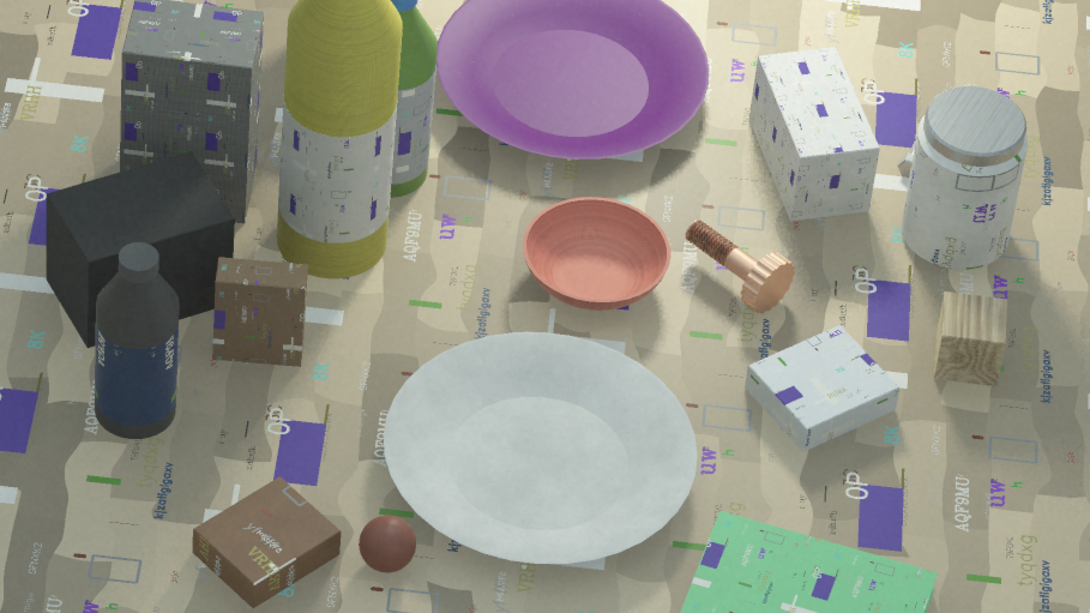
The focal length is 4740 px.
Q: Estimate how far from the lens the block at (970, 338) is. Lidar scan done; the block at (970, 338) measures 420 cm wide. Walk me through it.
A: 420 cm can't be right, so I'll go by the picture.
Real size: about 5.4 cm
Edges: (936, 334), (1005, 343)
Apparent size = sqrt((1005 - 936)^2 + (343 - 334)^2) = 70 px
Distance from the camera = focal length * real size / apparent size = 4740 * 5.4 / 70 = 365.7 cm
